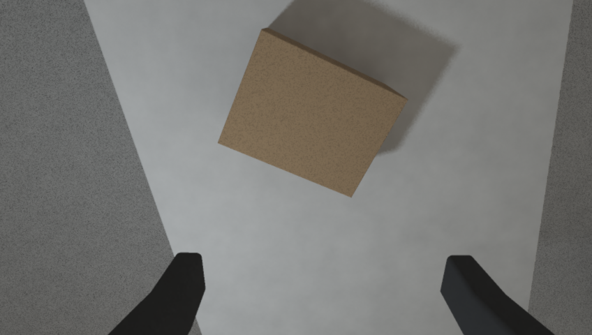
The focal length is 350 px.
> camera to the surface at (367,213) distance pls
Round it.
51 centimeters, roughly.
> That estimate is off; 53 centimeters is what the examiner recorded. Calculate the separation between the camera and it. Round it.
You said it's 53 centimeters.
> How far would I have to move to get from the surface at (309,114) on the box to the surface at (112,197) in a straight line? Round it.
Straight line: 129 centimeters.
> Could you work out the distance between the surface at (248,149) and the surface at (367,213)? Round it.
I get 24 centimeters.
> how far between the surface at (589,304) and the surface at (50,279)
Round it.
It comes to 252 centimeters.
